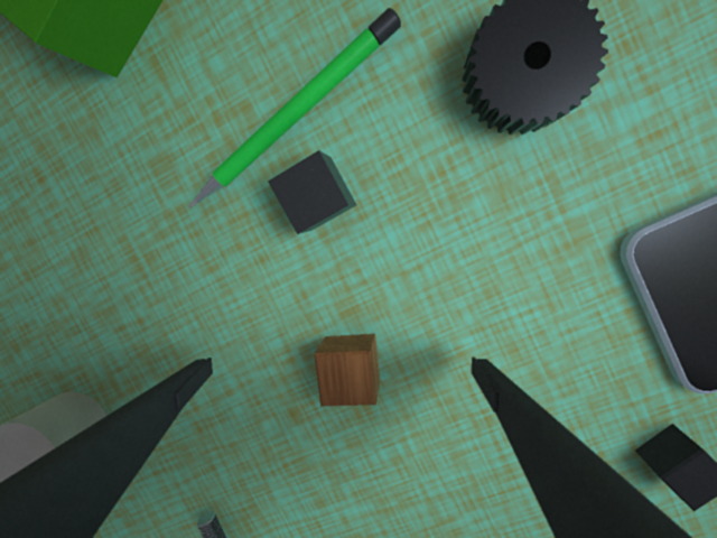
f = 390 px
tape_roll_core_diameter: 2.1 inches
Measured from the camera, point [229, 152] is 7.1 inches away.
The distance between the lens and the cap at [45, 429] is 7.3 inches.
